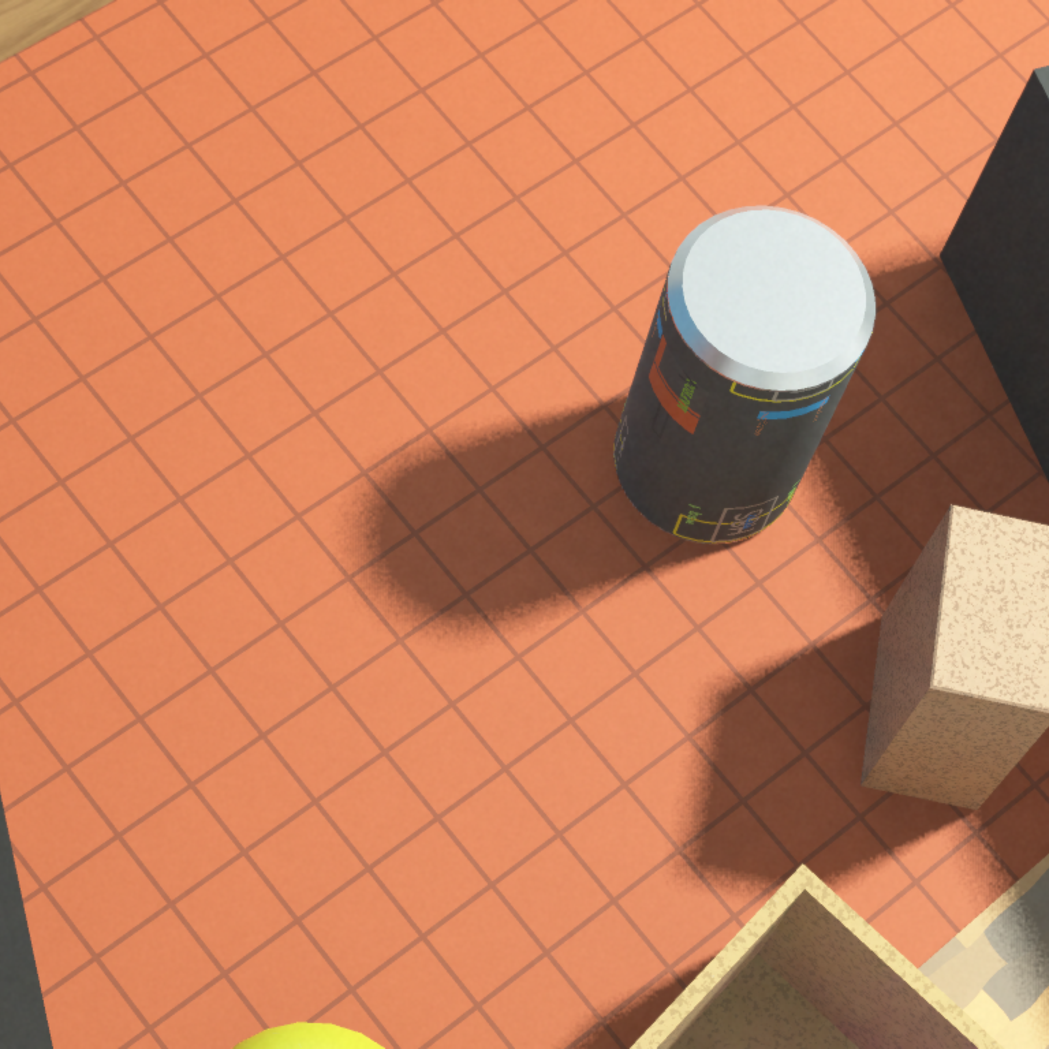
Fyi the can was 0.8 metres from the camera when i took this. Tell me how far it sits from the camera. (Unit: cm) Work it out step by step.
Distance: about 80.0 cm (from the question)
No estimate is needed, so the answer is 80.0 cm.
